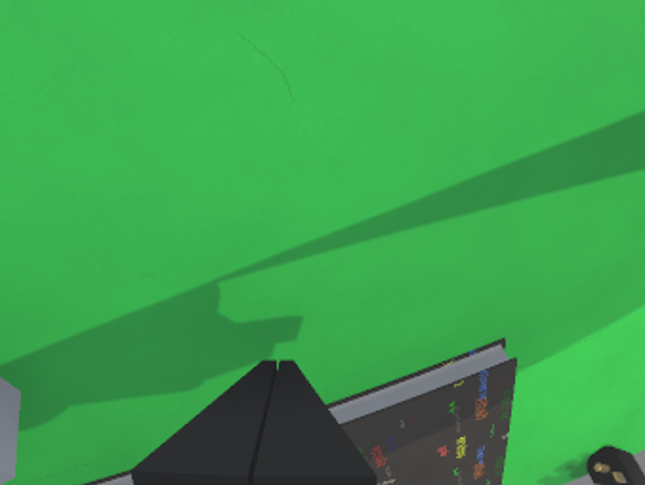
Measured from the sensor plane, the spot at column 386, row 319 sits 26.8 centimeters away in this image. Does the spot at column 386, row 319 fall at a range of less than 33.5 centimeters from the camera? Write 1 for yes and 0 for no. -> 1
